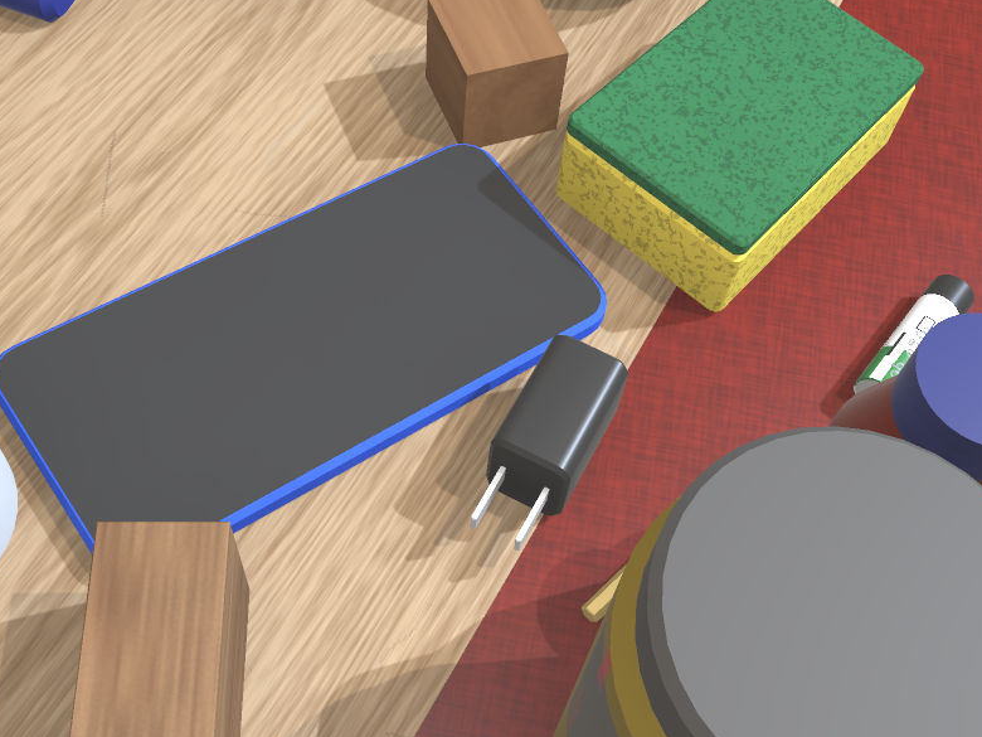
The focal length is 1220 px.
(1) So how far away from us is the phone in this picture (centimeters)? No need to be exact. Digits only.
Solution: 34
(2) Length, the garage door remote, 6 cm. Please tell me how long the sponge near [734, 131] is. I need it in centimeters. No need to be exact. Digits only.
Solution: 11
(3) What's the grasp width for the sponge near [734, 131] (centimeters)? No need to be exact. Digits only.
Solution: 7
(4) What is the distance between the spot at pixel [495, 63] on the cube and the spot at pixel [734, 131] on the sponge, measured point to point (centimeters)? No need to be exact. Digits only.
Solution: 7
